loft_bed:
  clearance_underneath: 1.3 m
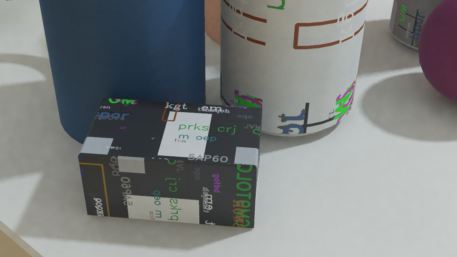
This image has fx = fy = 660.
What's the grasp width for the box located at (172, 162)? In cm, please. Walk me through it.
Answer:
Distance from the camera: about 24.4 cm
Edges: (79, 154), (259, 168)
Size in pixels = sqrt((259 - 79)^2 + (168 - 154)^2) = 181 px
True size = distance from the camera * size in pixels / focal length = 24.4 * 181 / 660 = 6.7 cm
